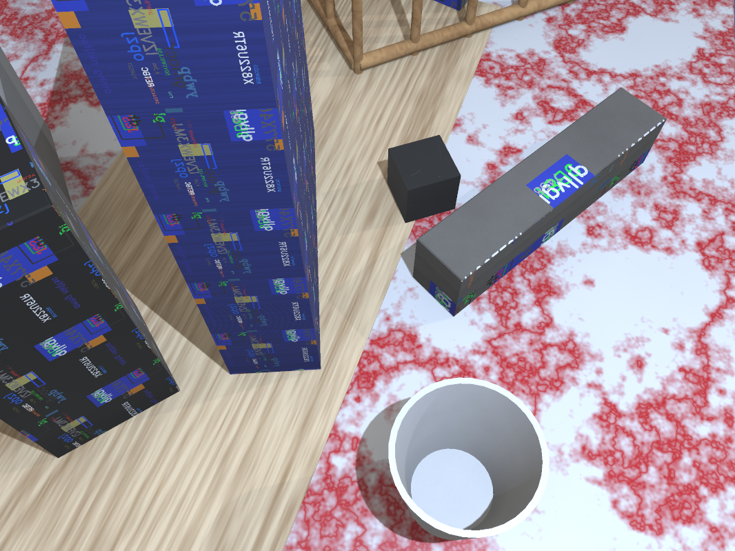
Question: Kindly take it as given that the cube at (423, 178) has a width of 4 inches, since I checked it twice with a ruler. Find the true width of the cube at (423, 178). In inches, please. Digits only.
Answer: 4

